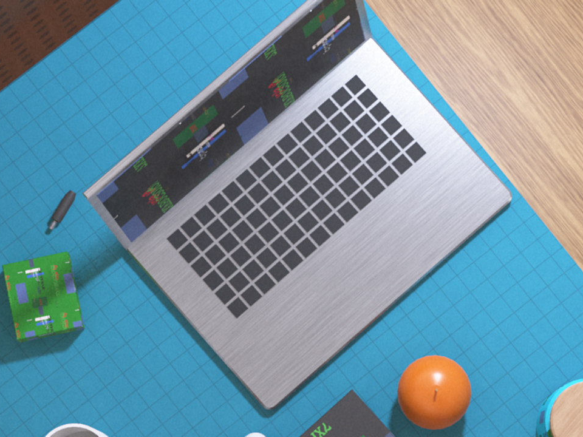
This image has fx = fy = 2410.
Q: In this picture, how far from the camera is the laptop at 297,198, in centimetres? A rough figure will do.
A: 251
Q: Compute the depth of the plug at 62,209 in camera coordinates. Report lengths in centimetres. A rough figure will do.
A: 251
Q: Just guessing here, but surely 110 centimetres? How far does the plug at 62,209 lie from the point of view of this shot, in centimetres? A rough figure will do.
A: 251
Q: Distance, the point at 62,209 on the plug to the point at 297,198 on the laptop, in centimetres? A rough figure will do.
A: 24
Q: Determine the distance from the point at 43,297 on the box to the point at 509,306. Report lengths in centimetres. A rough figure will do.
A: 48
